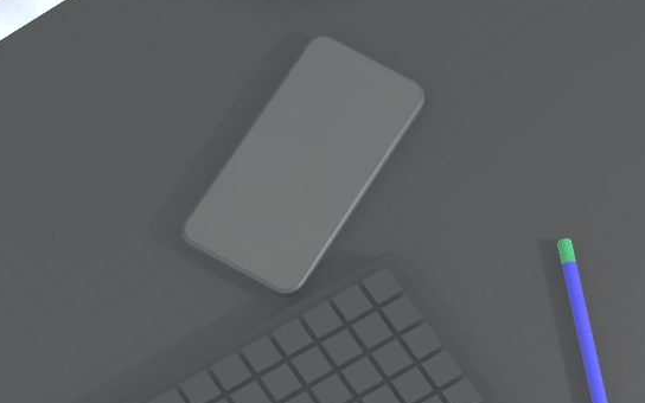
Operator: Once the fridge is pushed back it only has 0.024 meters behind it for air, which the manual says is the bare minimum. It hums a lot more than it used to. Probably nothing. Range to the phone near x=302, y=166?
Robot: Approximately 1.77 meters
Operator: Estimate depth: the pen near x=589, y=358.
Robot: Approximately 1.73 meters
